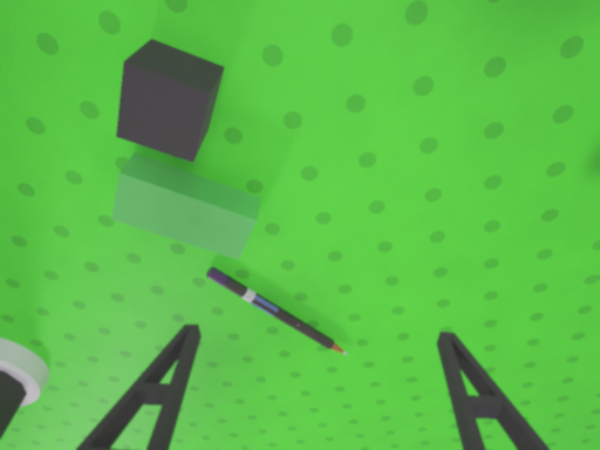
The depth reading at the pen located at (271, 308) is 292 millimeters.
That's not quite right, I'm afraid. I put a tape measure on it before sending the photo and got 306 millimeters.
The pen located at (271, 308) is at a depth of 306 millimeters.
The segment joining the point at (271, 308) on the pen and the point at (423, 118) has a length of 176 millimeters.
